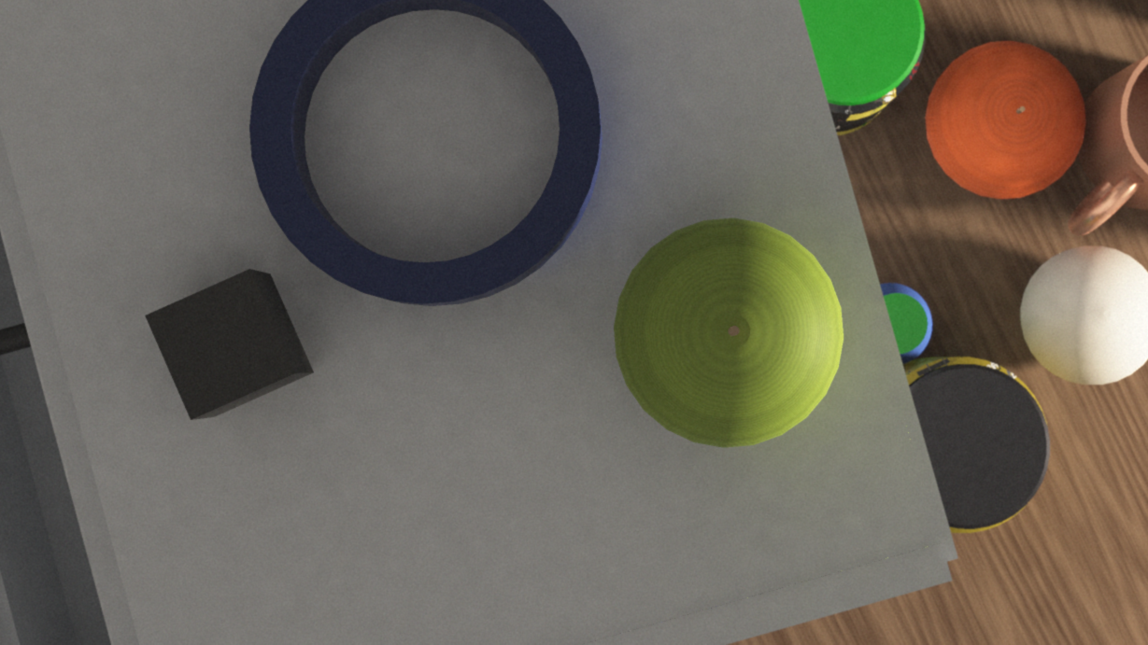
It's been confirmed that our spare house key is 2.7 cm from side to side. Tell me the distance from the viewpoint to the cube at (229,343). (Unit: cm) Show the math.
Real span ~ 3.7 cm
Opposite edges: (169, 370), (289, 317)
Span in pixels = sqrt((289 - 169)**2 + (370 - 317)**2) = 131 px
Focal length ~ 2040 px
Depth = focal length * real span / span in pixels = 2040 * 3.7 / 131 = 57.6 cm
